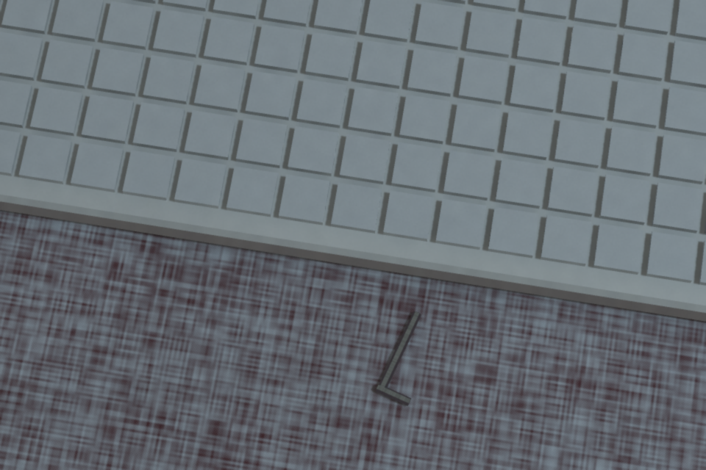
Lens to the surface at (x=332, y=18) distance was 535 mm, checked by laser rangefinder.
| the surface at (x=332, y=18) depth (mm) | 535 |
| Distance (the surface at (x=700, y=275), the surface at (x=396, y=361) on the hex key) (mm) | 83 |
